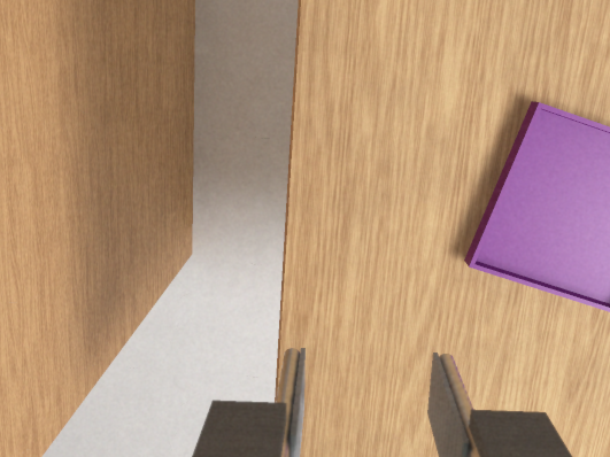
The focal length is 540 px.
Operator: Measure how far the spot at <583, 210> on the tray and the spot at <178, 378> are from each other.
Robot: 133.5 cm
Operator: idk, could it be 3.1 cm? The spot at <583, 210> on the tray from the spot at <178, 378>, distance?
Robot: 133.5 cm
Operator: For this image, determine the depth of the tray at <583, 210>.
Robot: 38.7 cm
